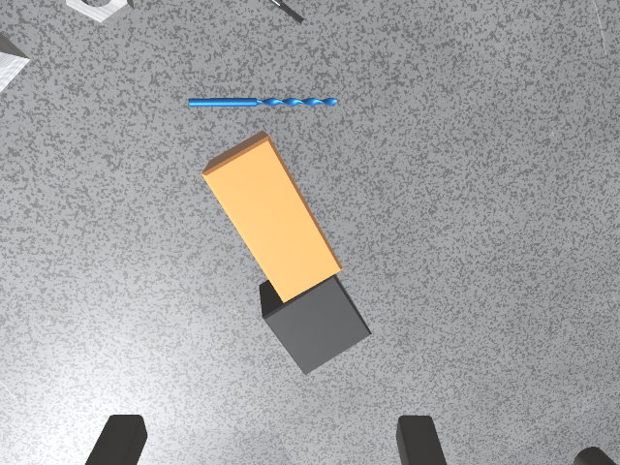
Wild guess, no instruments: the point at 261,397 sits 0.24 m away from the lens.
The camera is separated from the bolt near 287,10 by 0.15 m.
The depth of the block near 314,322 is 0.16 m.
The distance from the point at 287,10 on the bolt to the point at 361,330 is 0.13 m.
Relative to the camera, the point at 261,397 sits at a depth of 0.2 m.
